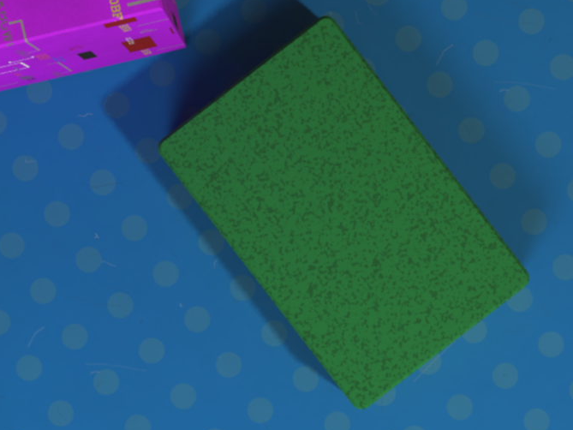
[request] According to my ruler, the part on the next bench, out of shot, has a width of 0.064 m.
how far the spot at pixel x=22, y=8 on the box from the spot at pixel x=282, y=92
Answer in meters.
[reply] 0.096 m.
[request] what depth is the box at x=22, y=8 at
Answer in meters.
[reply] 0.387 m.
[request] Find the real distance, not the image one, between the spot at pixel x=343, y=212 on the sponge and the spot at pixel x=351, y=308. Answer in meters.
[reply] 0.03 m.
